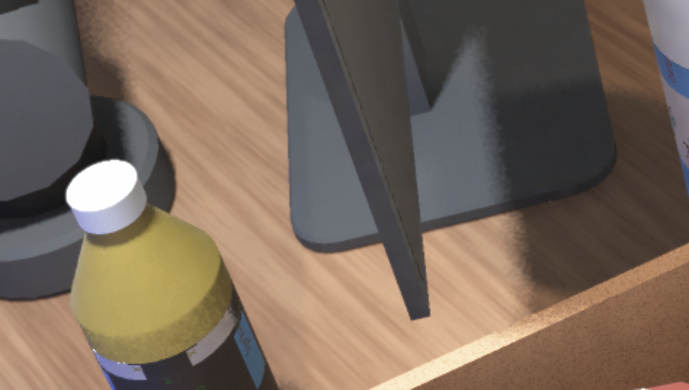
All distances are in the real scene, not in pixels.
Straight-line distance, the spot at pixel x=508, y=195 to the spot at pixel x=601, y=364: 22.1 cm.
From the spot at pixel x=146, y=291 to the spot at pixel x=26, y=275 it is 23.3 cm.
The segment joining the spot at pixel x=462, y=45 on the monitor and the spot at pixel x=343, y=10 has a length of 37.1 cm.
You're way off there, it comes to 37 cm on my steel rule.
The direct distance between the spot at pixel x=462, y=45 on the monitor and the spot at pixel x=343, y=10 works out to 37 cm.
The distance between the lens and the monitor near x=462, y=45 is 114.4 cm.
